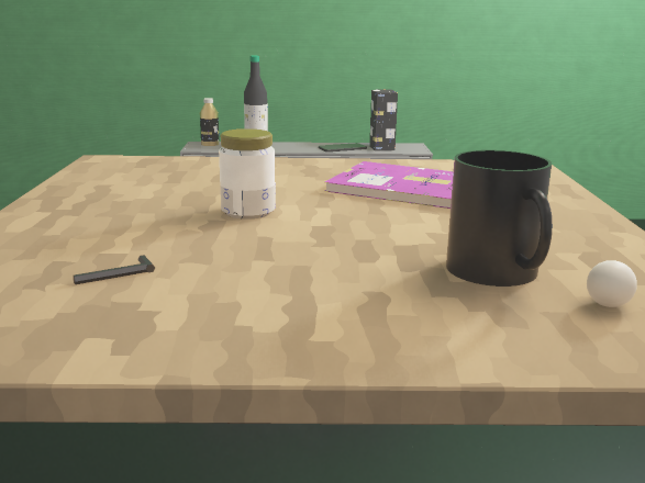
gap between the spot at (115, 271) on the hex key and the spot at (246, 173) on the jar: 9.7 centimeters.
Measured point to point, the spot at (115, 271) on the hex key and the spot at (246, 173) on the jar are 9.7 centimeters apart.
